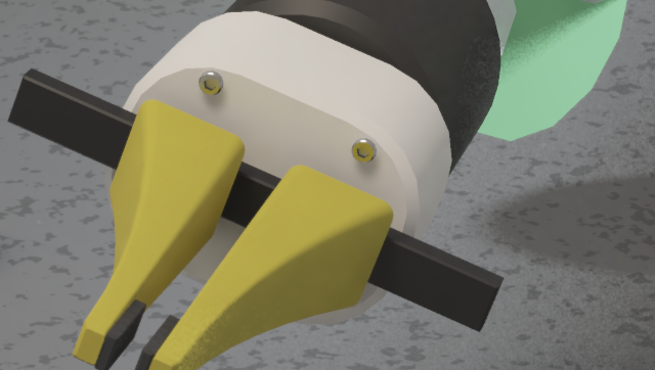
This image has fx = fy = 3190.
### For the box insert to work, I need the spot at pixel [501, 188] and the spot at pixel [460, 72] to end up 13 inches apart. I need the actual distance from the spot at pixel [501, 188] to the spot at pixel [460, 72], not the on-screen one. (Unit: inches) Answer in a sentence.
They're about 16.9 inches apart.

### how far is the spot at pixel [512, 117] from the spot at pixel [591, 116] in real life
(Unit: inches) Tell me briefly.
Somewhere around 15.6 inches.

